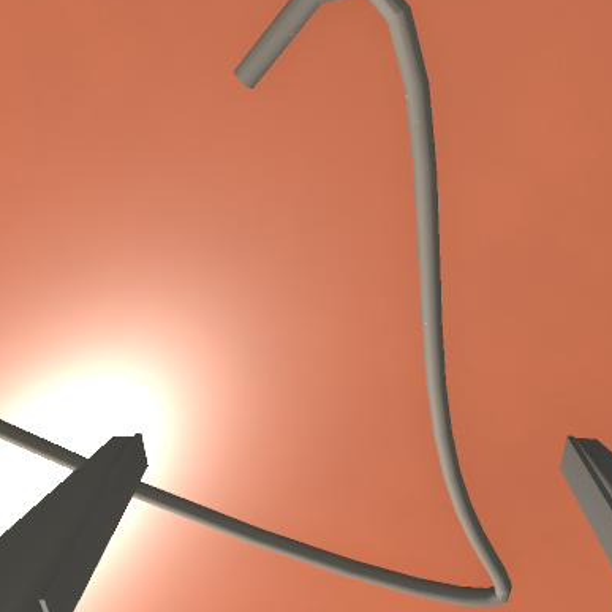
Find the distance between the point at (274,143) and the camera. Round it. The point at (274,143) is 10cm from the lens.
10cm.

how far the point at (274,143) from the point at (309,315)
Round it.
About 4cm.

